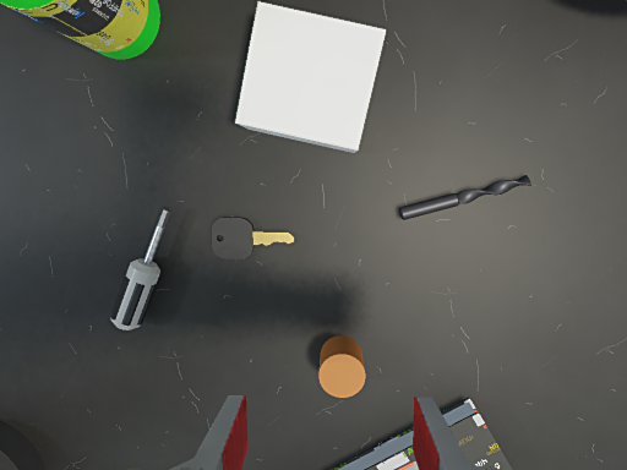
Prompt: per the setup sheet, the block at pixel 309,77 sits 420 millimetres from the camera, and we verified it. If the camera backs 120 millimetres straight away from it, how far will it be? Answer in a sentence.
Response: That would be 540 millimetres.

